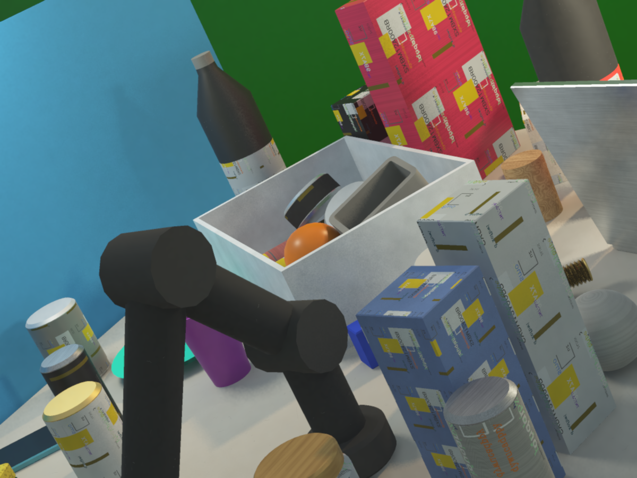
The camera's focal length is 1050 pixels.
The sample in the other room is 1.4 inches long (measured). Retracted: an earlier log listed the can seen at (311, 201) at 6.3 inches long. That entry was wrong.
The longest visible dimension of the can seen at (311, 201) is 3.3 inches.
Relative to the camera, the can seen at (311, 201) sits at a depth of 55.5 inches.
